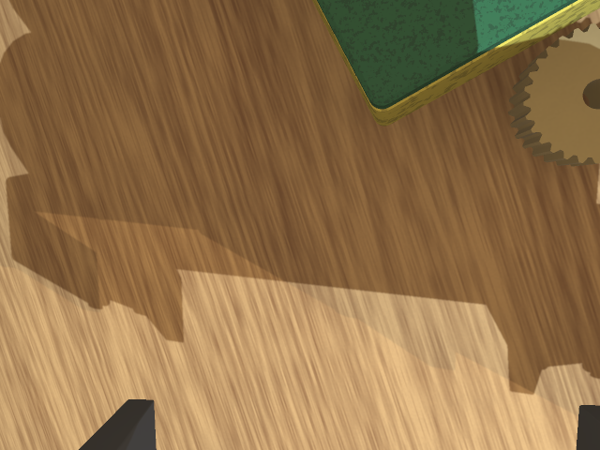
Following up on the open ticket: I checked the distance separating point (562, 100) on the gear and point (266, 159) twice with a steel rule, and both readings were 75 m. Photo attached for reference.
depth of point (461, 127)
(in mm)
108 mm.
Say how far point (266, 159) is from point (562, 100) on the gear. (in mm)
Roughly 75 mm. The 75 m figure must have the wrong number or unit.
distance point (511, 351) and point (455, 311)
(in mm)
18 mm.
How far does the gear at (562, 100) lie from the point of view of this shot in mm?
91 mm.
